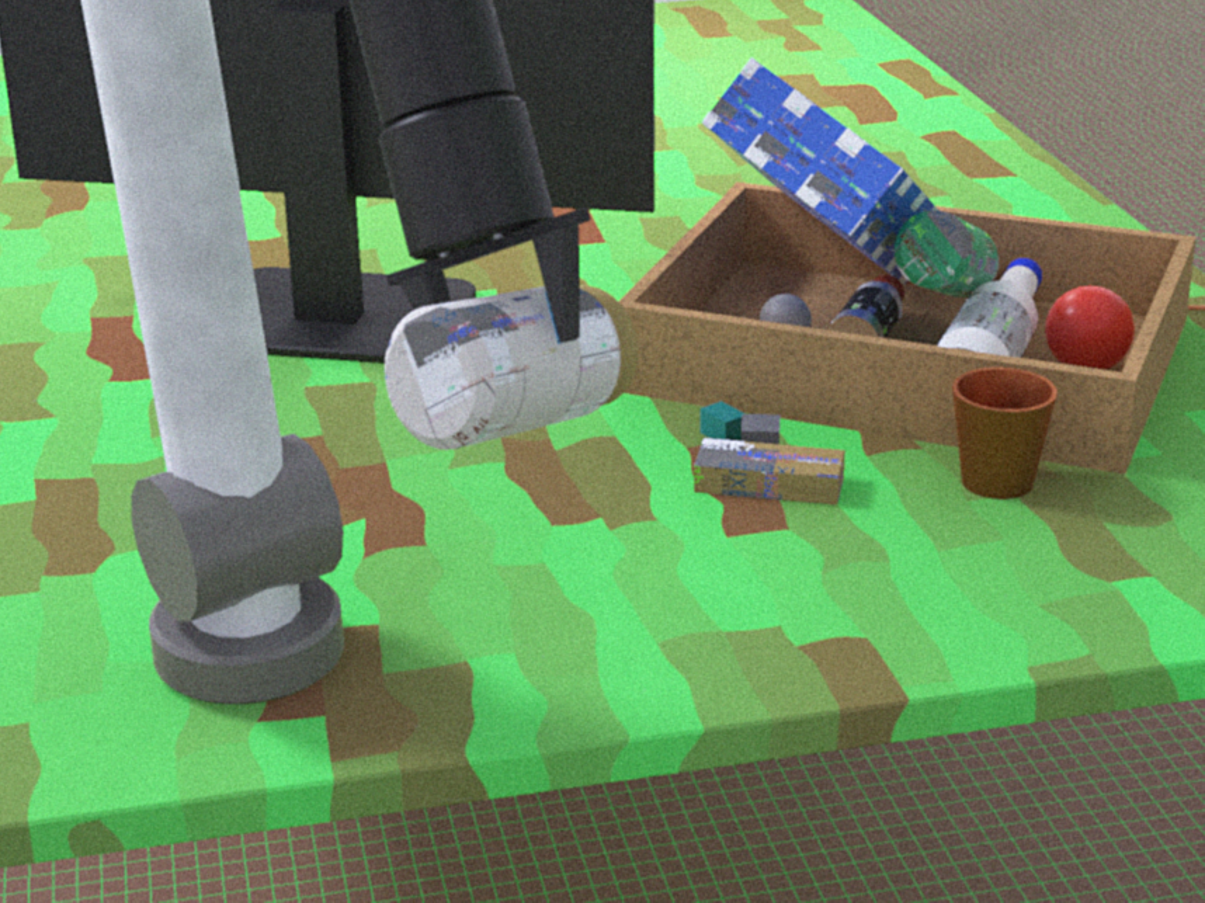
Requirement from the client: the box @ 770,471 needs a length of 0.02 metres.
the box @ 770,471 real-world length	0.11 metres
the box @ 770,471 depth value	1.52 metres
